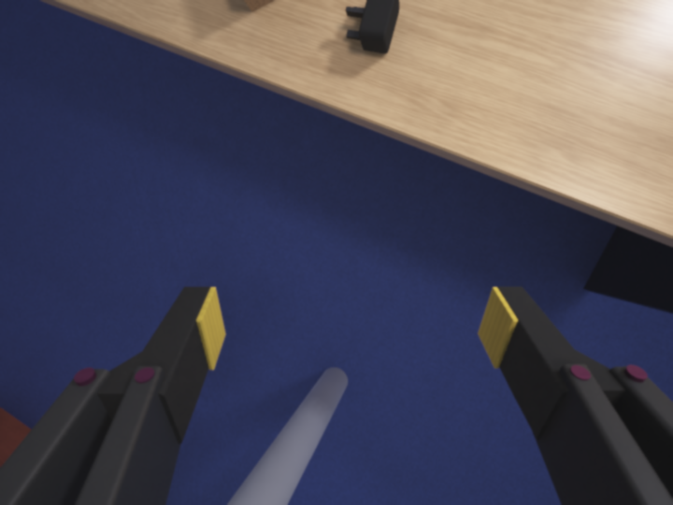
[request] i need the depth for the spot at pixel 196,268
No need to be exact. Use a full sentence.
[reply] The distance between the lens and the spot at pixel 196,268 is 133 cm.
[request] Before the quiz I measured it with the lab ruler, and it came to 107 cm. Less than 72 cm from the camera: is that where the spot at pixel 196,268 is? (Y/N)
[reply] N
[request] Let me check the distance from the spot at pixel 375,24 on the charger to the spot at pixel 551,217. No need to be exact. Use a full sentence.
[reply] Taking depth into account, the spot at pixel 375,24 on the charger and the spot at pixel 551,217 are 78 cm apart.
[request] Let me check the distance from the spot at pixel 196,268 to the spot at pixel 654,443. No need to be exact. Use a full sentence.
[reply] Going straight from the spot at pixel 196,268 to the spot at pixel 654,443 covers 111 cm.
